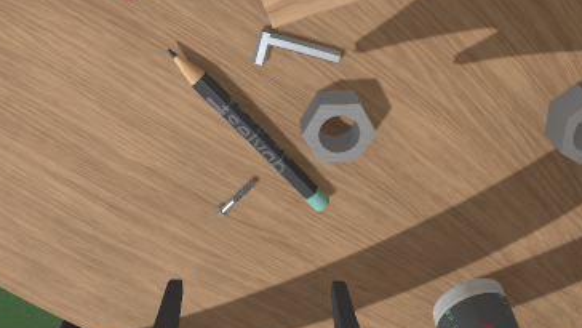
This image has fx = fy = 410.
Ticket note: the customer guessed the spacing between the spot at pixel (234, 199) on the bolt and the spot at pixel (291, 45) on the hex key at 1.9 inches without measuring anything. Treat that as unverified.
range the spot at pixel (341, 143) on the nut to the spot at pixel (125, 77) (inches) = 4.6
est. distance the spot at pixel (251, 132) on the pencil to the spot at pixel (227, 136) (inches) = 0.7
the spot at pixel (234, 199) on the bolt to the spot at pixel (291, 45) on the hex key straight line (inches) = 3.8
